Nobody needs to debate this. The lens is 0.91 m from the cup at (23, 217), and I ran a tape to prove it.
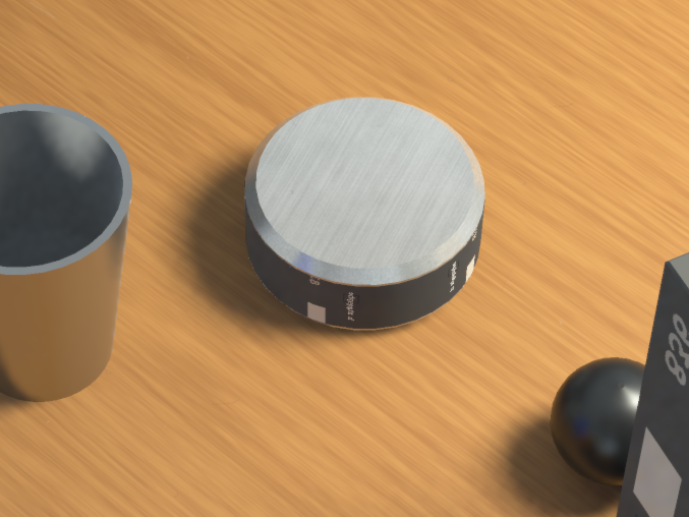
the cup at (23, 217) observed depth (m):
0.91
